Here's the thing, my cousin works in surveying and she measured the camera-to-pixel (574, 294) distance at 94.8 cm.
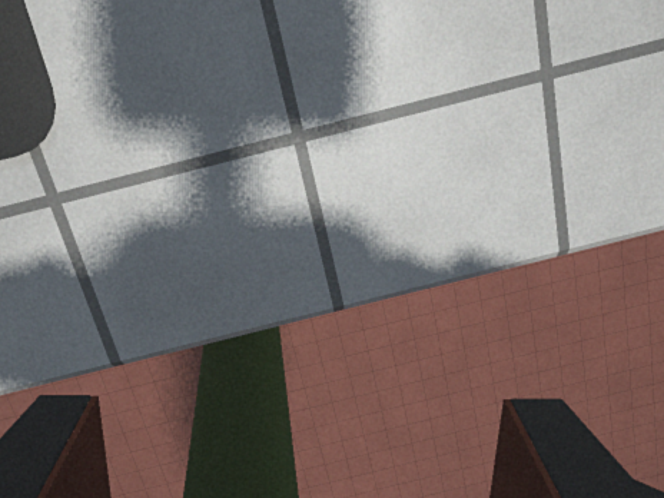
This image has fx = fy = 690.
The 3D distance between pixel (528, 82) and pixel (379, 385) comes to 83.1 cm.
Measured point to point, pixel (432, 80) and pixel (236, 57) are 4.2 cm apart.
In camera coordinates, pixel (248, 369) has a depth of 66 cm.
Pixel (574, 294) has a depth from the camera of 94.8 cm.
